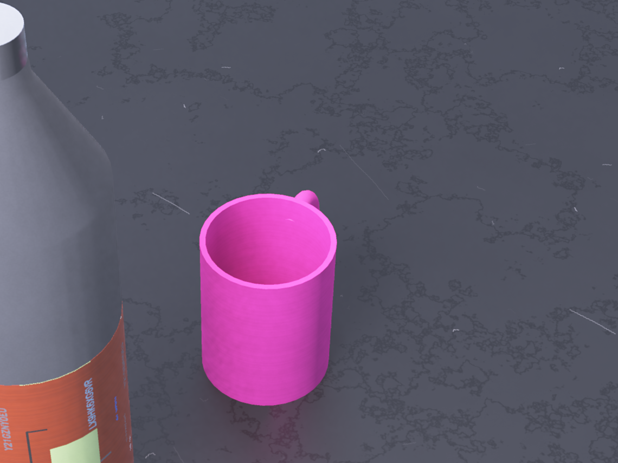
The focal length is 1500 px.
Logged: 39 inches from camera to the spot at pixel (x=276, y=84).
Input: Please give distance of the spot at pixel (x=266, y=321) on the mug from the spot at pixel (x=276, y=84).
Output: 11 inches.
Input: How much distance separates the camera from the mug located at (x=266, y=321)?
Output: 29 inches.
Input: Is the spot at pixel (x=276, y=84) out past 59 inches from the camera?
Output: No.
